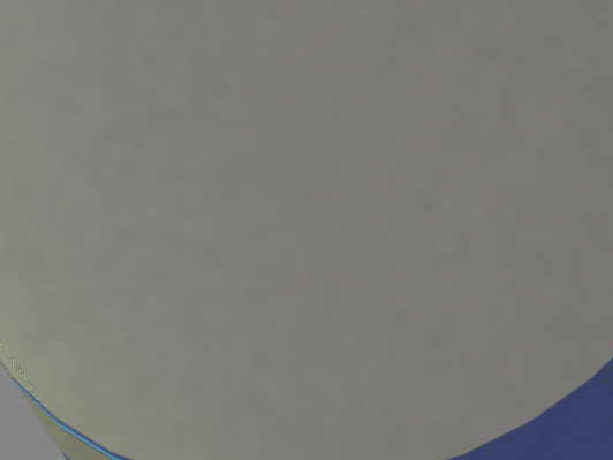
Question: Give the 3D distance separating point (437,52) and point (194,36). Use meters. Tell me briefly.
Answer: Close to 0.018 m.

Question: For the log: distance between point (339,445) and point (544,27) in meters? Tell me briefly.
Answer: Close to 0.046 m.

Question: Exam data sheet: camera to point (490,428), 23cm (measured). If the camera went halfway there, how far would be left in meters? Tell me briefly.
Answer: It works out to 0.115 m.

